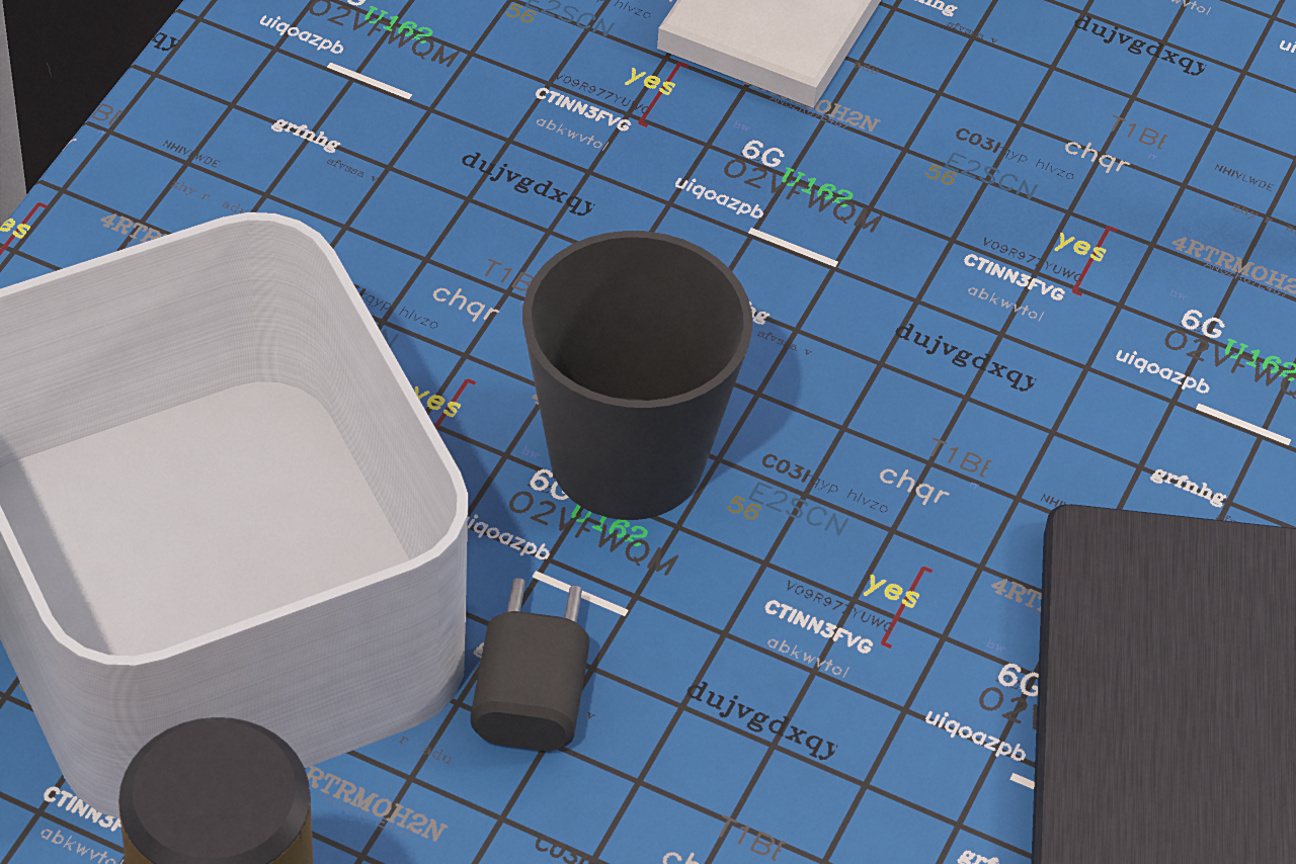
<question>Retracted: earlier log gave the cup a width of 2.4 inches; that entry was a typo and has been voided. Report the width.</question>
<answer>2.8 inches</answer>
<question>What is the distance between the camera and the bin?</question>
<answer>48.7 inches</answer>
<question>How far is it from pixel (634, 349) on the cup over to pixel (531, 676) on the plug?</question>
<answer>5.5 inches</answer>
